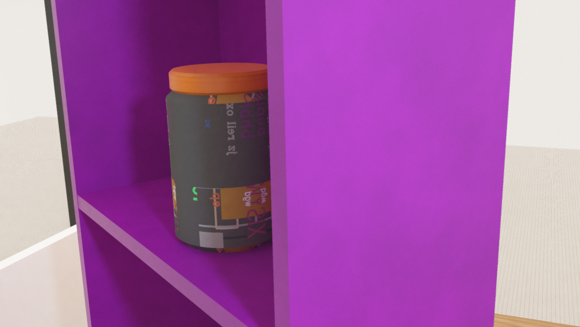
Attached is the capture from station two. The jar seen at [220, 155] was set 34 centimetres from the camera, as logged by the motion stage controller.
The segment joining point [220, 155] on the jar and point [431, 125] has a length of 12 centimetres.
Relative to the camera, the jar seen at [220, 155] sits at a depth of 34 centimetres.
